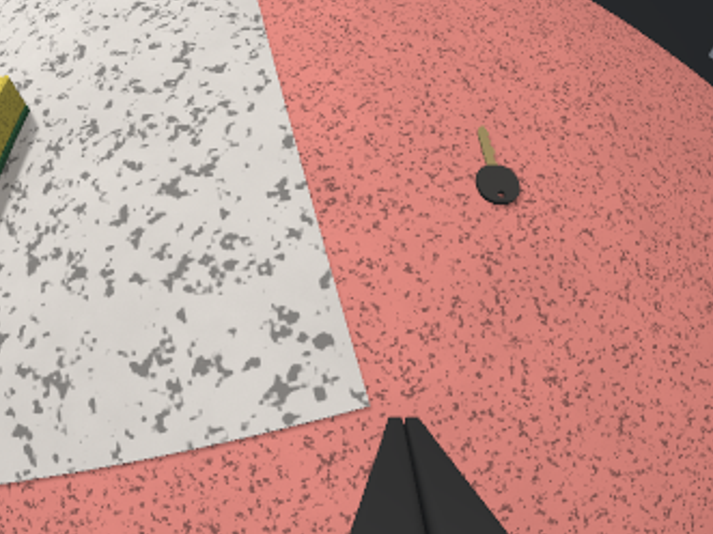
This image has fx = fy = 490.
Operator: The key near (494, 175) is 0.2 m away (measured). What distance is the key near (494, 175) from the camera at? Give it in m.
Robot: 0.2
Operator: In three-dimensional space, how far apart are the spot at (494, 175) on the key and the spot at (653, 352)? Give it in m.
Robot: 0.1
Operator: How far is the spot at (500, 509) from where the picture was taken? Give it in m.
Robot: 0.147
